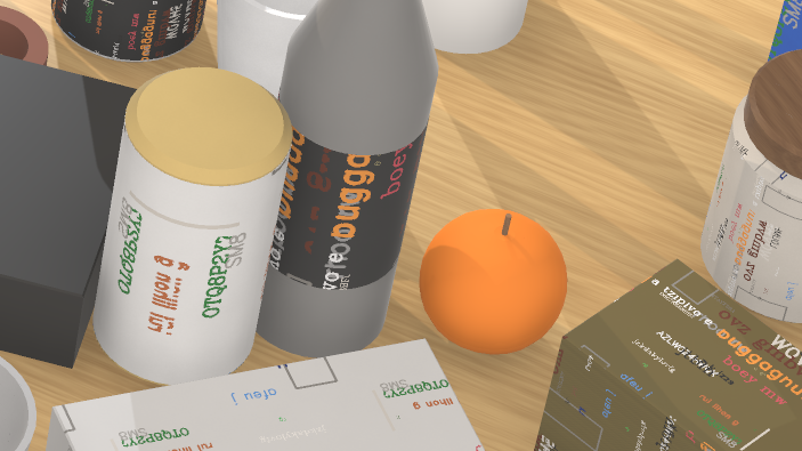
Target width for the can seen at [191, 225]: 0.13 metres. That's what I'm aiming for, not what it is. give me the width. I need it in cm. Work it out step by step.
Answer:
Distance from the camera ≈ 207.4 cm
Opposite edges: (110, 213), (272, 240)
Apparent span = √((272 − 110)² + (240 − 213)²) = 164 px
Focal length ≈ 5260 px
Real span = distance from the camera × apparent span ÷ focal length = 207.4 × 164 ÷ 5260 = 6.5 cm
